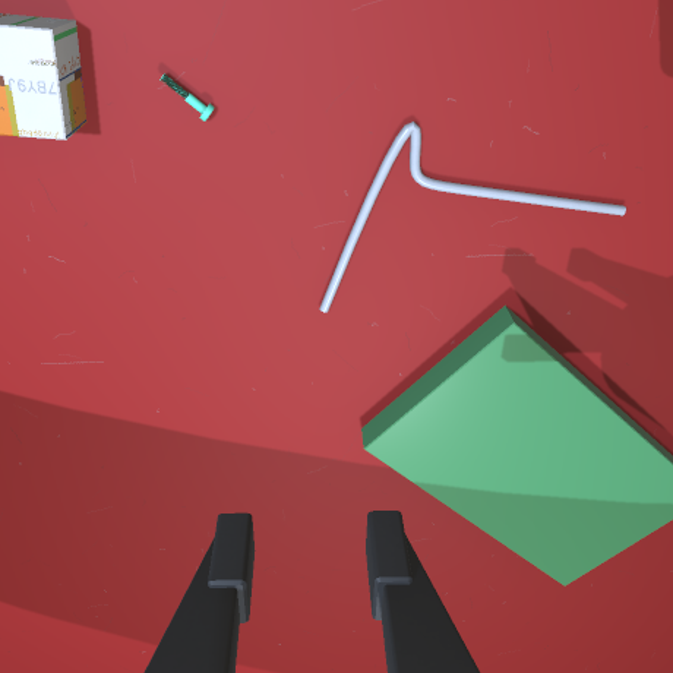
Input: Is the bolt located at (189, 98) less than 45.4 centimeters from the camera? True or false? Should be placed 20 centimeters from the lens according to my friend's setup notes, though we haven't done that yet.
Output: true
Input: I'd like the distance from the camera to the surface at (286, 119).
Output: 36.5 centimeters
